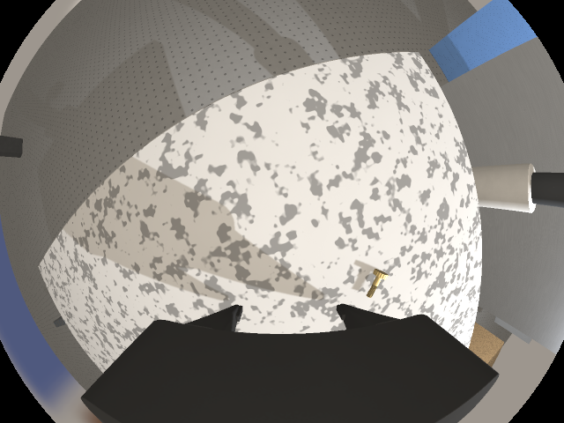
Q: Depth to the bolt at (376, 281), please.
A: 12.4 cm
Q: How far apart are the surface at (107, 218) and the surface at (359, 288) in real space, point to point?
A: 21.6 cm
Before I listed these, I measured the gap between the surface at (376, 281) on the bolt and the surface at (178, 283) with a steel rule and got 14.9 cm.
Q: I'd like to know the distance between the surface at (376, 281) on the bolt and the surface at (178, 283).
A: 14.9 cm
